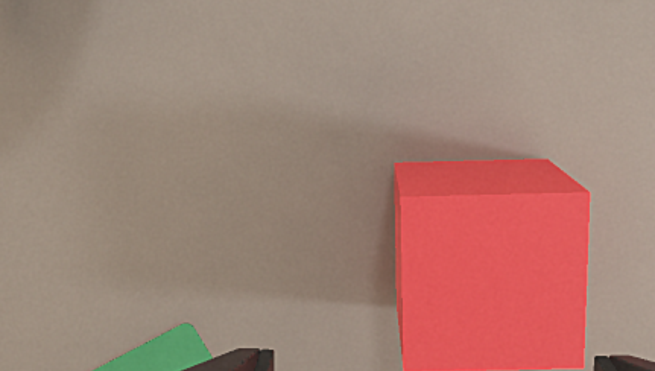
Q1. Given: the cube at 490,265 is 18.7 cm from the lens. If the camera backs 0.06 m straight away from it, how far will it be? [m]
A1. 0.247 m

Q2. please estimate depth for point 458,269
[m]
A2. 0.188 m

